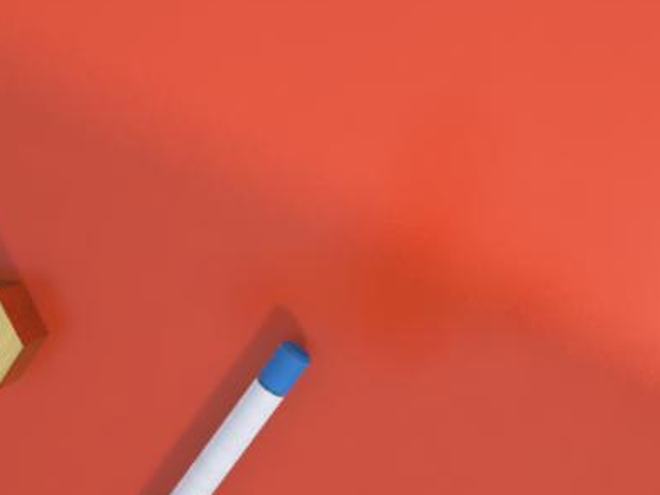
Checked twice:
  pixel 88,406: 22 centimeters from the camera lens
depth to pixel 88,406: 22 centimeters.
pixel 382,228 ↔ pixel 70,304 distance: 8.2 centimeters.
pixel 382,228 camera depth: 20.4 centimeters.
